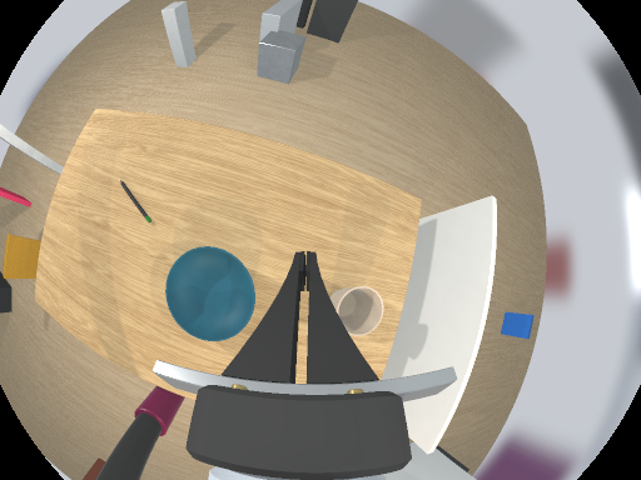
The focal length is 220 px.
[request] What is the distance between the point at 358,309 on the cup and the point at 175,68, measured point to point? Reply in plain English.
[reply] Straight-line distance, the point at 358,309 on the cup to the point at 175,68: 238.8 cm.
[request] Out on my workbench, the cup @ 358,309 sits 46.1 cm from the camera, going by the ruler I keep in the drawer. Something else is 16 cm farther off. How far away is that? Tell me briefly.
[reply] Going by the figure you gave, it's 62.1 cm.
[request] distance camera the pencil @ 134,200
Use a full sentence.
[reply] Relative to the camera, the pencil @ 134,200 sits at a depth of 37 cm.
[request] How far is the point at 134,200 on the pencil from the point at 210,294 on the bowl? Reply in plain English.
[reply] Straight-line distance, the point at 134,200 on the pencil to the point at 210,294 on the bowl: 28.9 cm.
